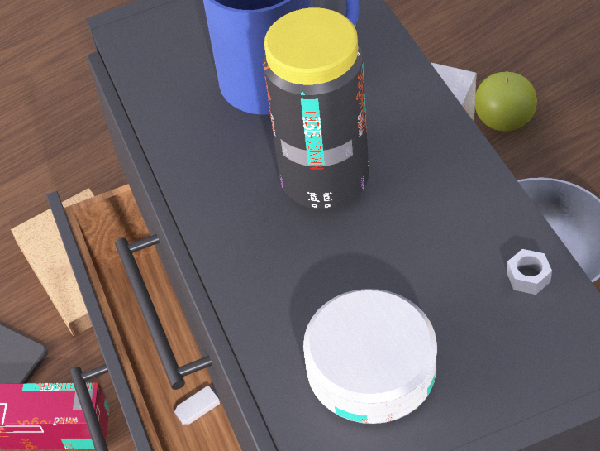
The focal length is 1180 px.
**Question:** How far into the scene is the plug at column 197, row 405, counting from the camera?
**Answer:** approx. 112.5cm

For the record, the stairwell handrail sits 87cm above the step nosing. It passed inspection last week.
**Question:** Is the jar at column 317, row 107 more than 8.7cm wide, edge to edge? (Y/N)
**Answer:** N

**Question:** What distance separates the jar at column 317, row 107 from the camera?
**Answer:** approx. 78.5cm

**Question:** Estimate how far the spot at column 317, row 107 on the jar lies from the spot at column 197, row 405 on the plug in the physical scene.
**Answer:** approx. 44.2cm

